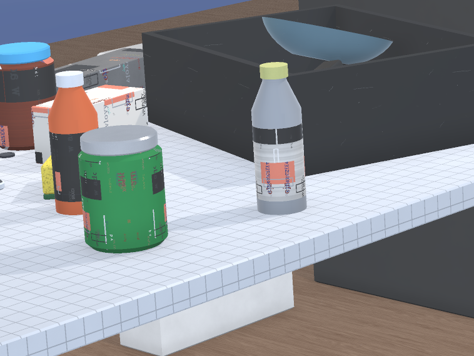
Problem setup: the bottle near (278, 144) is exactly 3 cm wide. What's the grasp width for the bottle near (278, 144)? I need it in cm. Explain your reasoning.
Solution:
Actual size ≈ 3.0 cm, as given
There's nothing to calculate: the width is 3.0 cm.
